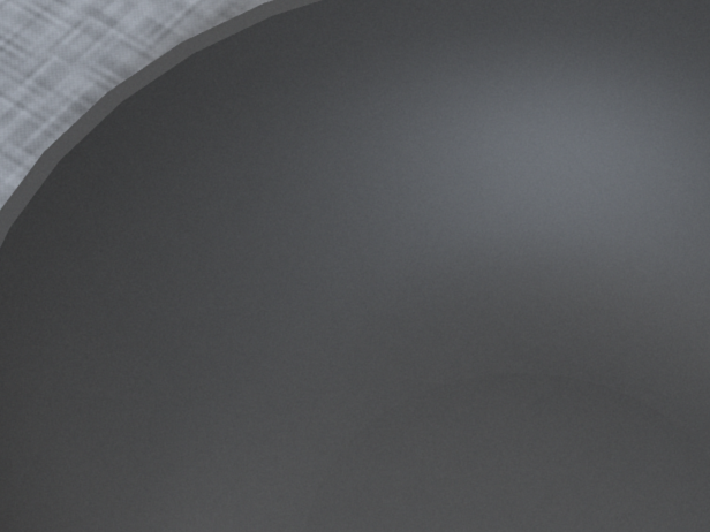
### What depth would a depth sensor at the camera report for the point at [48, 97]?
47.6 centimetres

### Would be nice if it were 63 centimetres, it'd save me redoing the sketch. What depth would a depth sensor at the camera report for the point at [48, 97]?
47.6 centimetres

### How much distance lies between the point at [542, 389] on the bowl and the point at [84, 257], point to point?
7.5 centimetres

